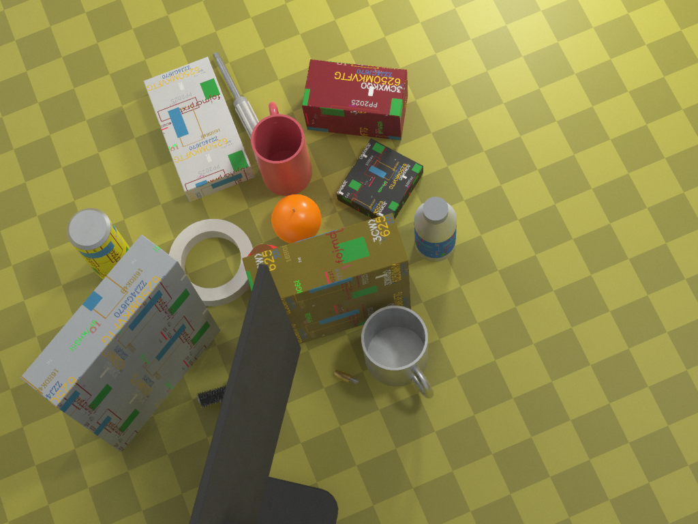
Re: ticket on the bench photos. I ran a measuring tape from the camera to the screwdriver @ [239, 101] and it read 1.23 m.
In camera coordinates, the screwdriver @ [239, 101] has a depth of 1.23 m.
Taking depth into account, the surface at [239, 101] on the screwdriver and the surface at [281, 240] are 0.15 m apart.
